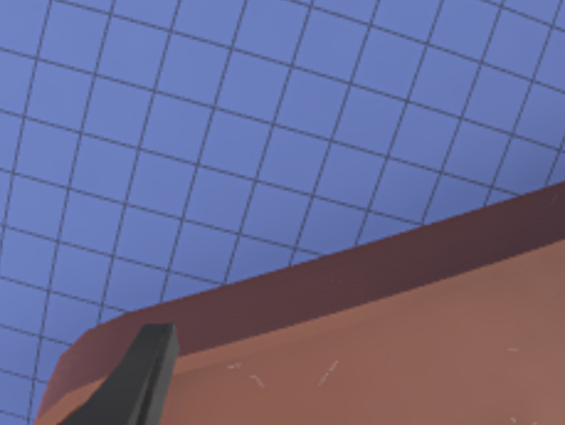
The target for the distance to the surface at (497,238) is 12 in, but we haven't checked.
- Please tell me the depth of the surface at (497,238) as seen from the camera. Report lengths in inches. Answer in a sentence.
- That's 6 in.
